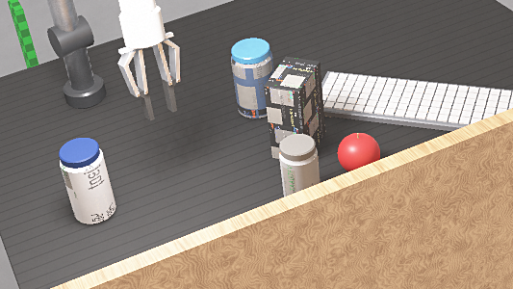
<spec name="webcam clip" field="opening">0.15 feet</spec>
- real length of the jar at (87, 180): 0.5 feet
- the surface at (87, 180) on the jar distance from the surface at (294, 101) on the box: 1.2 feet
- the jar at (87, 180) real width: 0.2 feet
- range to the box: 5.1 feet
